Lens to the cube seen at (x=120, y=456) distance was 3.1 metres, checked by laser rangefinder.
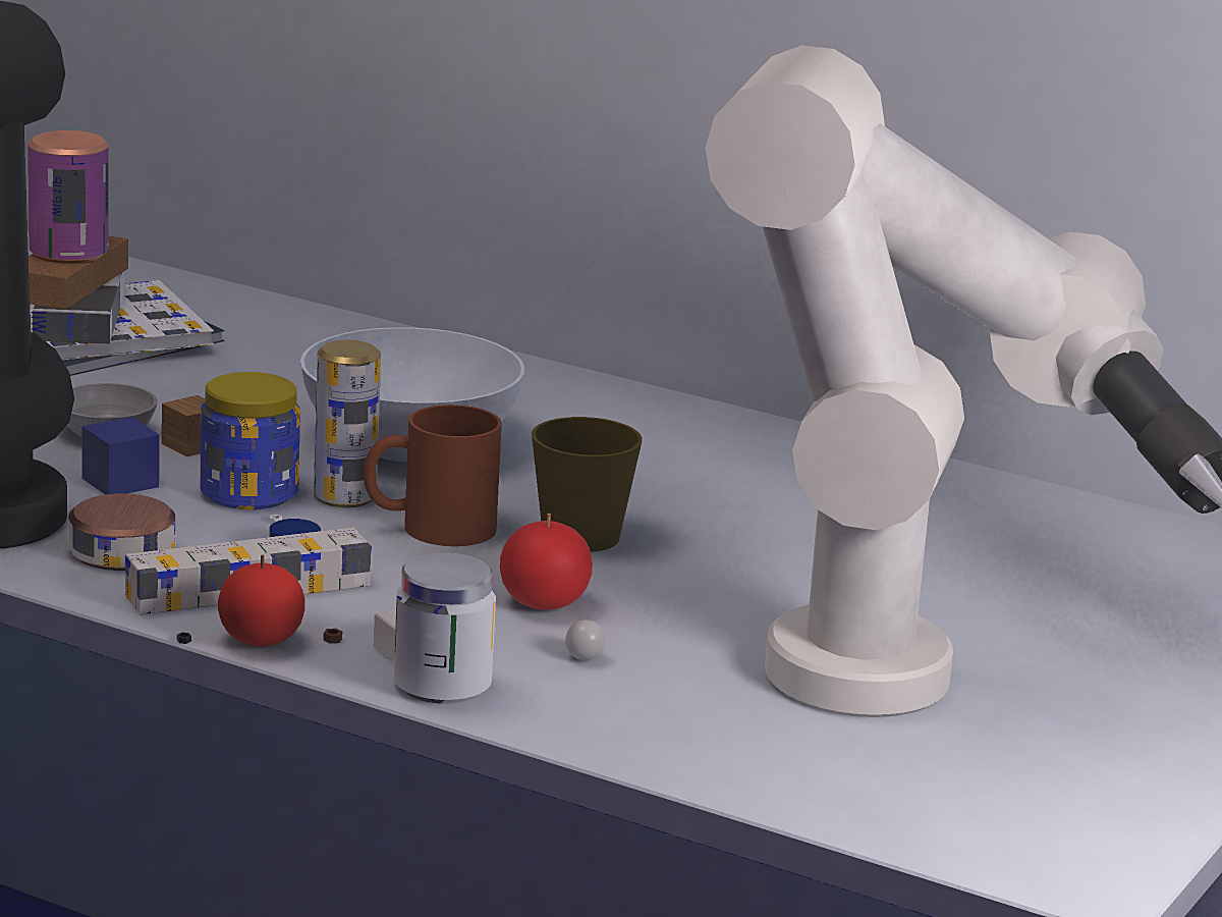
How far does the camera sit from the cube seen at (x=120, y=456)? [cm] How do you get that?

Distance from the camera ≈ 310.0 cm (as stated)
There's nothing to calculate: the depth is 310.0 cm.
